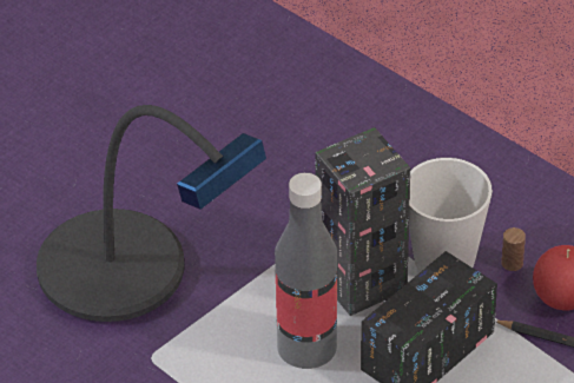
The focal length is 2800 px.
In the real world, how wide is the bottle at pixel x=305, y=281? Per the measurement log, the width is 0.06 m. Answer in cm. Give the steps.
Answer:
Real span ≈ 6.0 cm, as given
There's nothing to calculate: the width is 6.0 cm.
